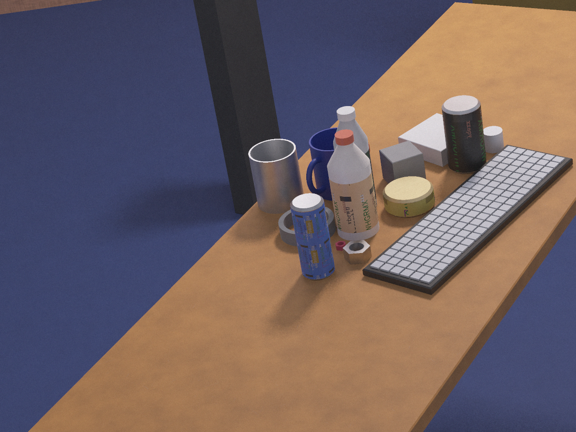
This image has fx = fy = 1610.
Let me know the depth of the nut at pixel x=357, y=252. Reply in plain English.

The depth is 2.56m.

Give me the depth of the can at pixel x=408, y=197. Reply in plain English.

Approximately 2.65m.

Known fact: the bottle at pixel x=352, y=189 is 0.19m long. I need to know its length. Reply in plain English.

You said it's 0.19m.

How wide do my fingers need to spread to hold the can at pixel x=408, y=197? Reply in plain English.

0.08m

